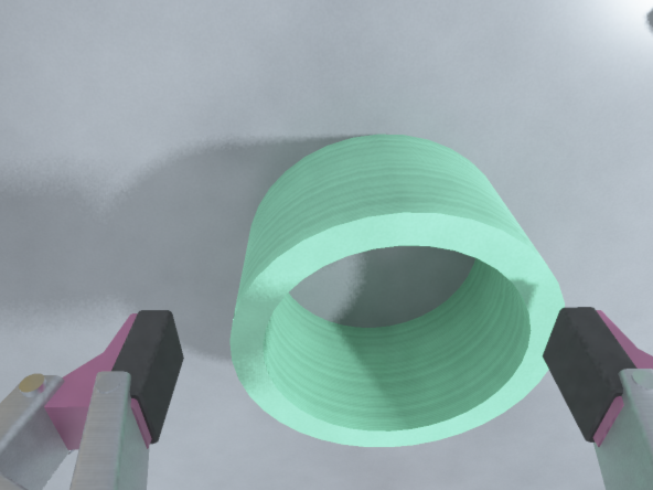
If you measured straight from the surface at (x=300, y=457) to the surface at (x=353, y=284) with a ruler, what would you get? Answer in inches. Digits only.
4.8

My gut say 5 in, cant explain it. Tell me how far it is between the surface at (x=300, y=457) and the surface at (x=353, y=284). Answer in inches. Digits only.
4.8

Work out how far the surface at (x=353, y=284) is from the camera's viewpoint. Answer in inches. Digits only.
7.2

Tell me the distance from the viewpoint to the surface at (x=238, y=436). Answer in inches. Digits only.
9.4

